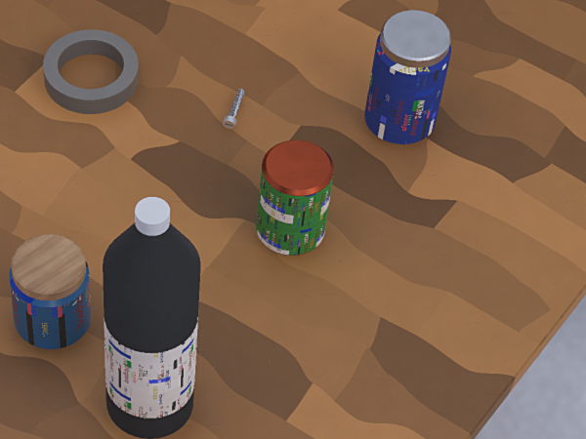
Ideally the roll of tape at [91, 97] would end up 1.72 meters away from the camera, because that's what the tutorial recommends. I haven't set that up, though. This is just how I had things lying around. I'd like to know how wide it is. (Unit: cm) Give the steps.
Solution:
Distance ≈ 193.9 cm
Endpoints: (43, 71), (138, 71)
Span in pixels = 138 − 43 = 95 px
Focal length ≈ 1710 px
True span = distance × span in pixels / focal length = 193.9 × 95 / 1710 = 10.8 cm
